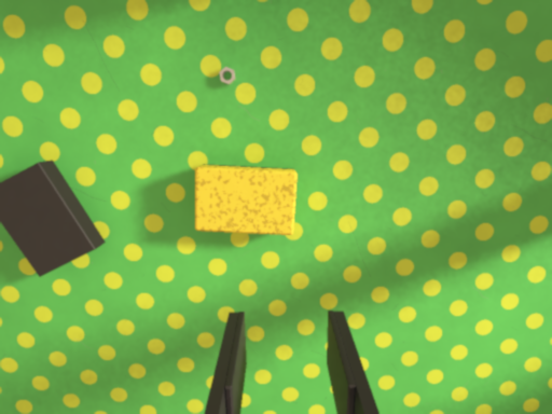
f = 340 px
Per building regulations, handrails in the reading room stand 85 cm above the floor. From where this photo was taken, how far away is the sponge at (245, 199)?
Approximately 30.9 cm
